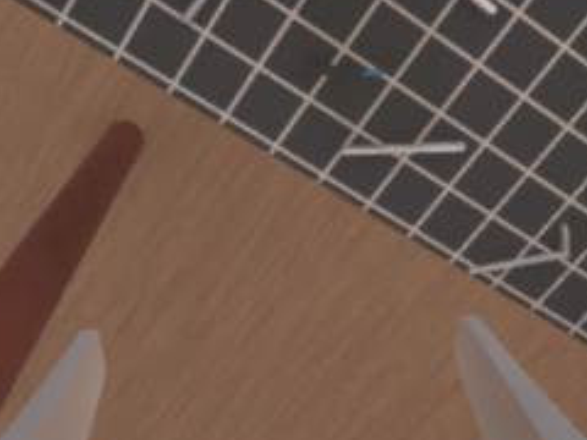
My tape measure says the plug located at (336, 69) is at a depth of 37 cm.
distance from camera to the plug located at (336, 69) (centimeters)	37
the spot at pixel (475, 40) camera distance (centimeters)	37.3
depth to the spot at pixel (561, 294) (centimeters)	47.7
